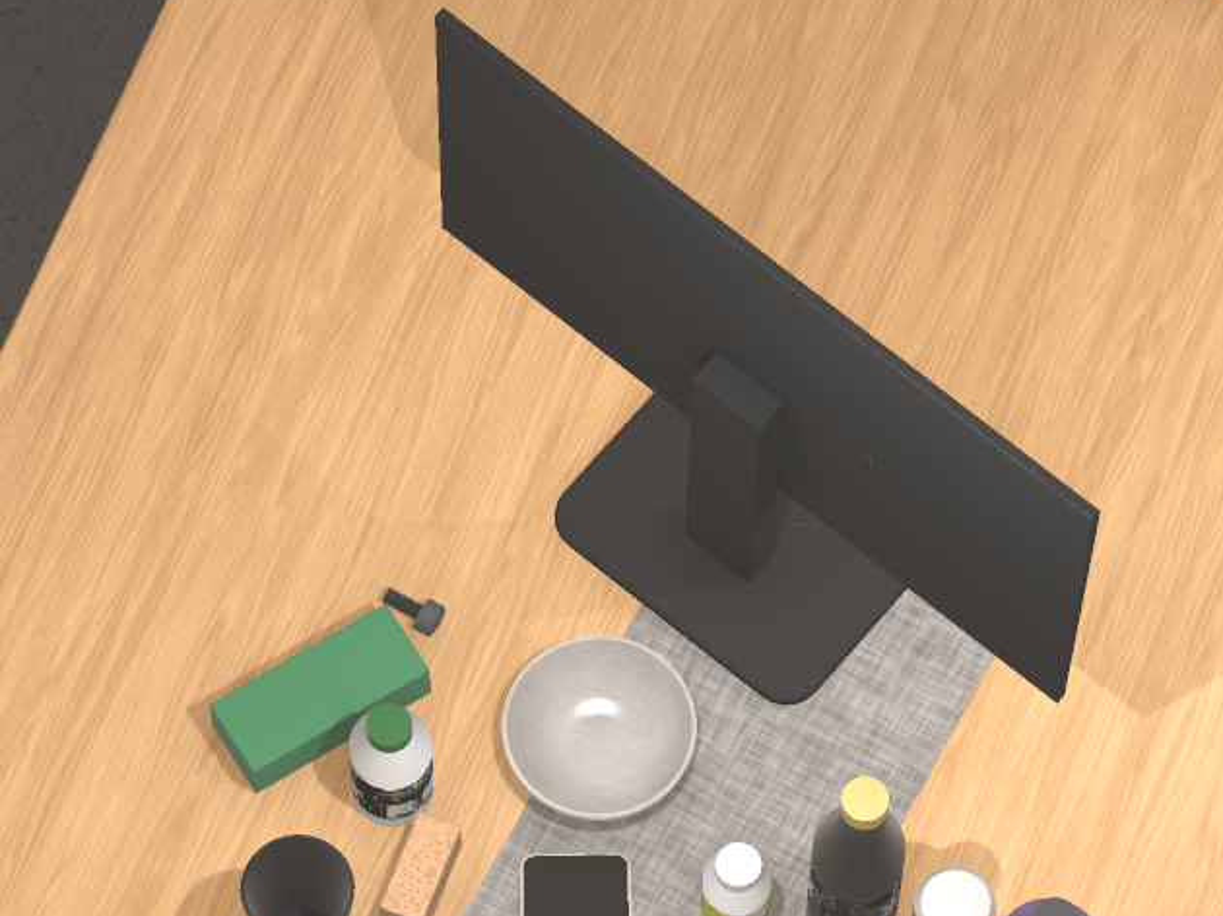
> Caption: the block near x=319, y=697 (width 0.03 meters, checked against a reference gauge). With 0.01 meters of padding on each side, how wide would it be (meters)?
0.05
